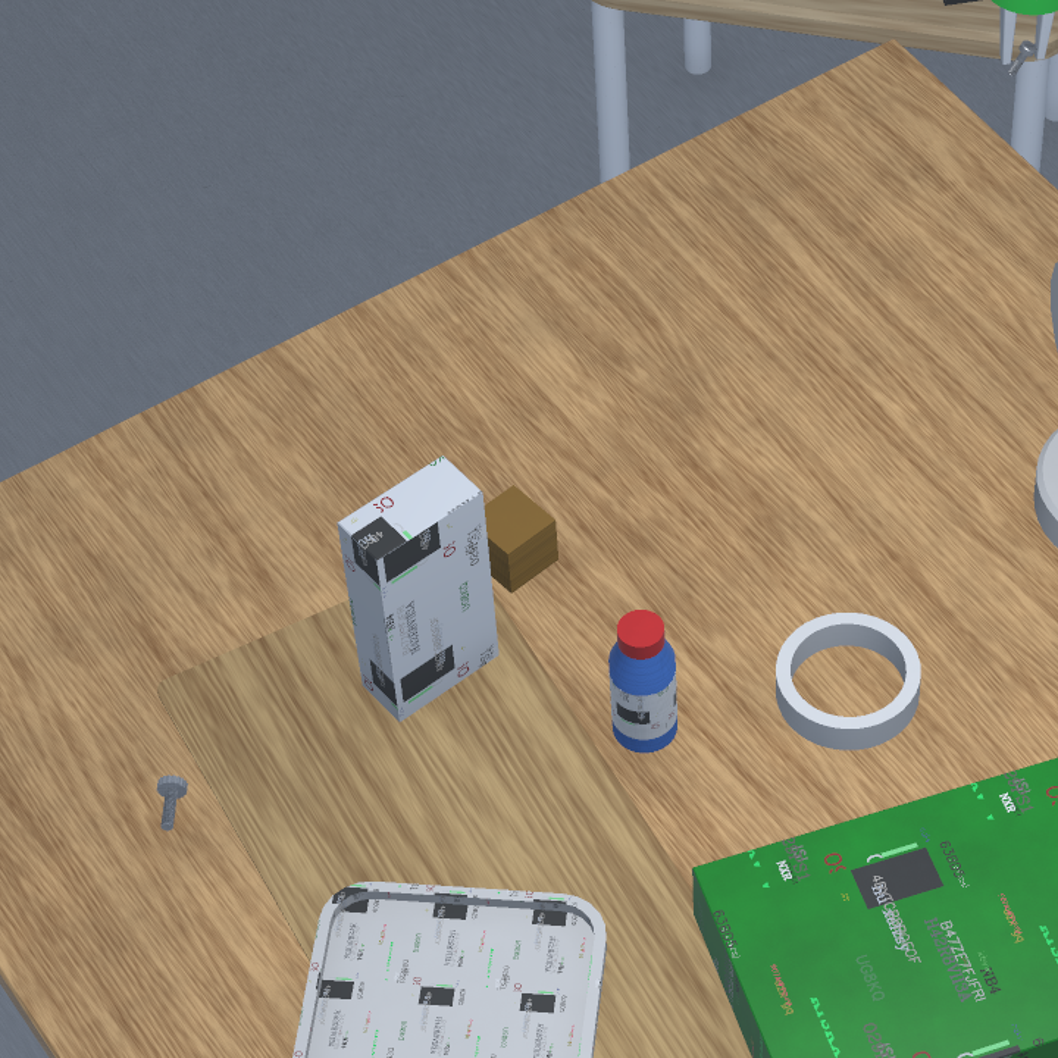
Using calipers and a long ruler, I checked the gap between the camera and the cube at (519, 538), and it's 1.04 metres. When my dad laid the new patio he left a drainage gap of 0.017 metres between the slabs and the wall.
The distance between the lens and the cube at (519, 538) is 1.04 metres.
